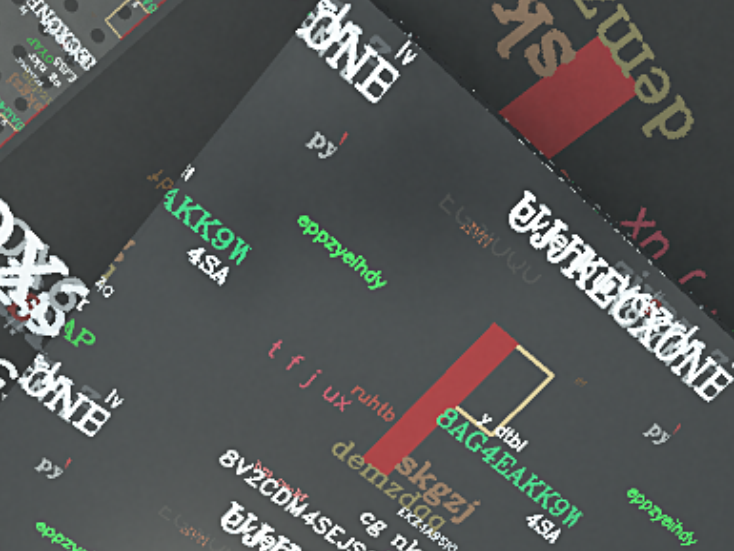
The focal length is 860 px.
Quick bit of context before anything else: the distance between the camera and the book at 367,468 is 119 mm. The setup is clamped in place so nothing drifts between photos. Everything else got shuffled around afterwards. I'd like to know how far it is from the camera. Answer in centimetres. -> 11.9 cm
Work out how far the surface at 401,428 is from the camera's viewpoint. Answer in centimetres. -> 11.7 cm
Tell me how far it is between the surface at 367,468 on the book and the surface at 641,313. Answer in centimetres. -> 4.3 cm
